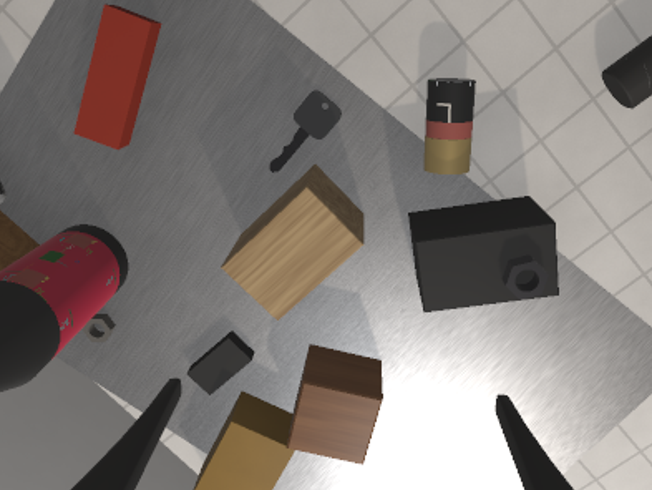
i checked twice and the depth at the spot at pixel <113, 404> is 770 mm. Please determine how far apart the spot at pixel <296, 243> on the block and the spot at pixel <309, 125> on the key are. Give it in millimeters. 64 mm.
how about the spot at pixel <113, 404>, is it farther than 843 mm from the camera No.
